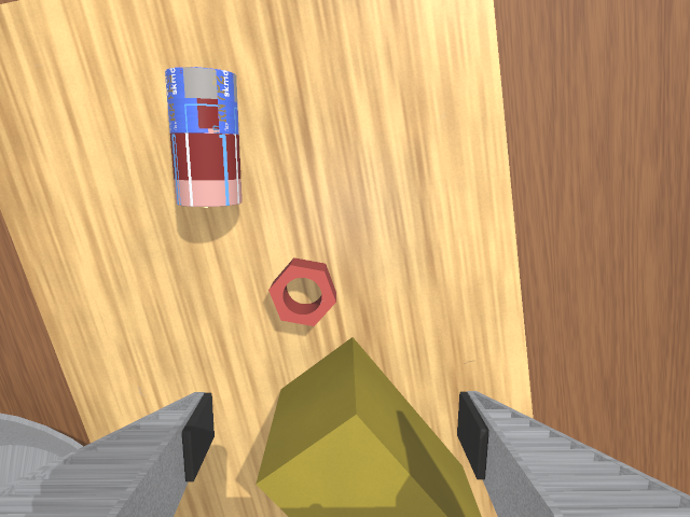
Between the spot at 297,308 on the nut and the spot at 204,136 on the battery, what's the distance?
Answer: Around 82 millimeters.
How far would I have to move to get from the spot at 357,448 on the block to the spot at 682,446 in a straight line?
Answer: It comes to 187 millimeters.
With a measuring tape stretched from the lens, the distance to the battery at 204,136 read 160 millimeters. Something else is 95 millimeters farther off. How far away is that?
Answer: That would be 255 millimeters.
